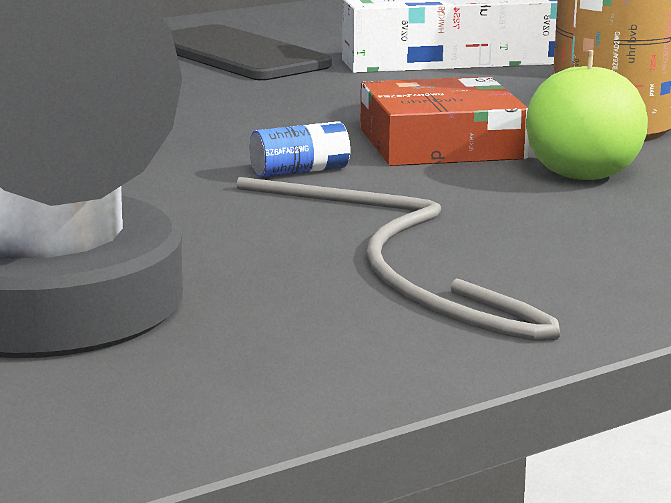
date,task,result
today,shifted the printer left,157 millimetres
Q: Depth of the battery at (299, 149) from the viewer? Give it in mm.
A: The camera is 883 millimetres from the battery at (299, 149).
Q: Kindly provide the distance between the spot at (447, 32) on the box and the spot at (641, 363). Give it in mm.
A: That's roughly 500 millimetres.
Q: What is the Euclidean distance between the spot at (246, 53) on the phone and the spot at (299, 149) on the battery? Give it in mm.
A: That's roughly 271 millimetres.
